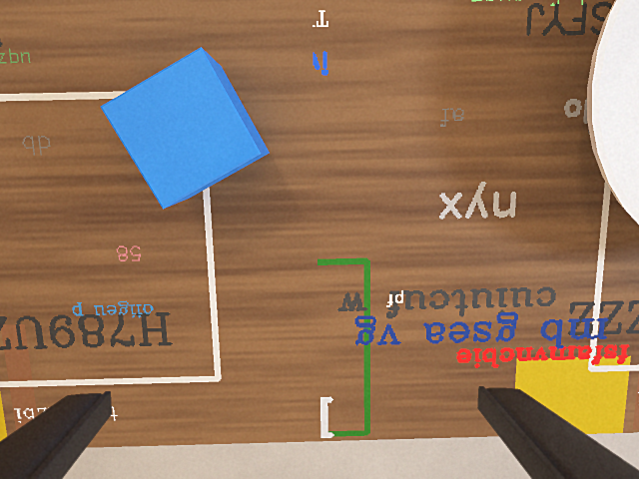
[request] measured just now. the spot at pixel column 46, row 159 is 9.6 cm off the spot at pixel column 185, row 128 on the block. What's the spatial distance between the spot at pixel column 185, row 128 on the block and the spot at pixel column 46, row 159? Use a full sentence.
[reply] The Euclidean distance from the spot at pixel column 185, row 128 on the block to the spot at pixel column 46, row 159 measures 9.6 cm.
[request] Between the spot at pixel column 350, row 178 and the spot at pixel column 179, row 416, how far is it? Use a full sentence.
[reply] A straight line from the spot at pixel column 179, row 416 to the spot at pixel column 350, row 178 would be 16.3 cm long.
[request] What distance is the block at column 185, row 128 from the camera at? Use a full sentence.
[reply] The camera is separated from the block at column 185, row 128 by 19.5 cm.
